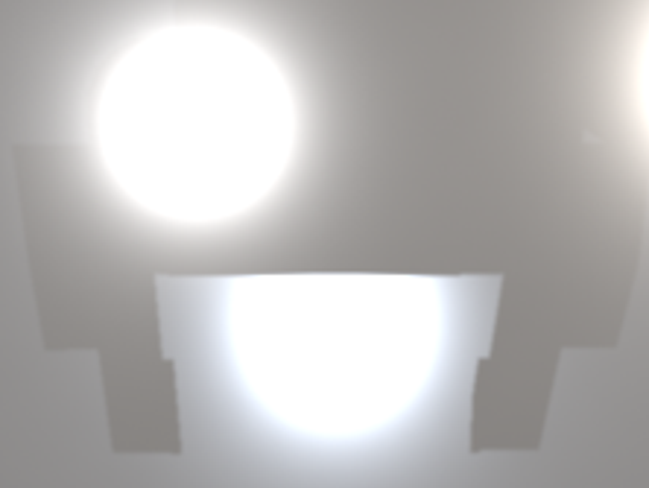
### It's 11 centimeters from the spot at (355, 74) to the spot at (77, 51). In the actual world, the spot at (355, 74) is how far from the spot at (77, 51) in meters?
It's 0.11 meters.

